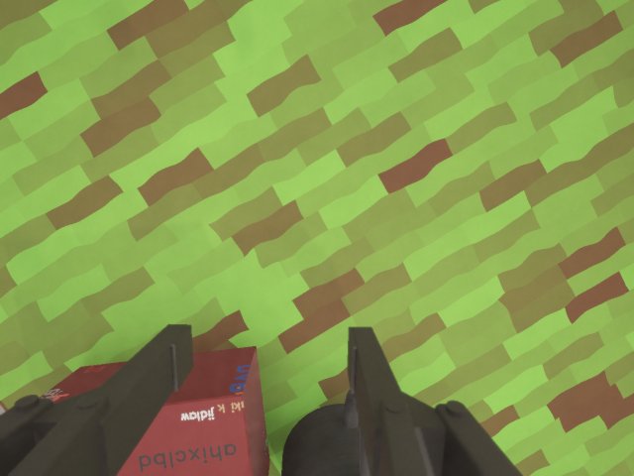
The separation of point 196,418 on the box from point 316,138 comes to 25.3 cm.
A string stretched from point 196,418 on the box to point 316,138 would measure 25.3 cm.
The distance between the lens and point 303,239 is 32.9 cm.
